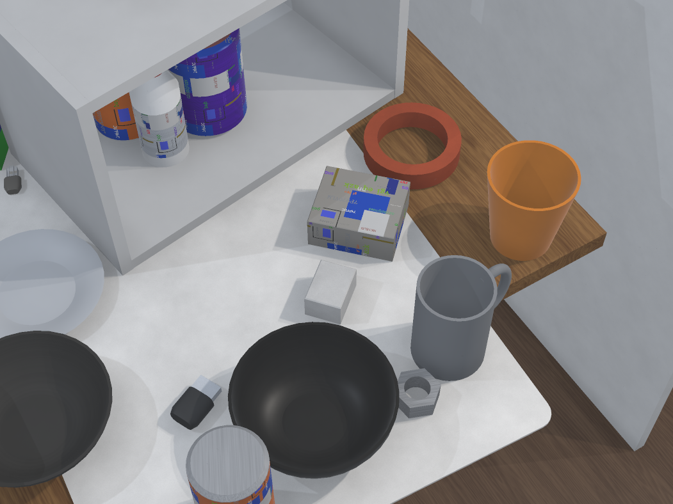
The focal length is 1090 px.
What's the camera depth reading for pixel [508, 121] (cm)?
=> That's 169.6 centimeters.
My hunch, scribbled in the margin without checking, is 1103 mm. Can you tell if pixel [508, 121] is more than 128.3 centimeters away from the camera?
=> yes
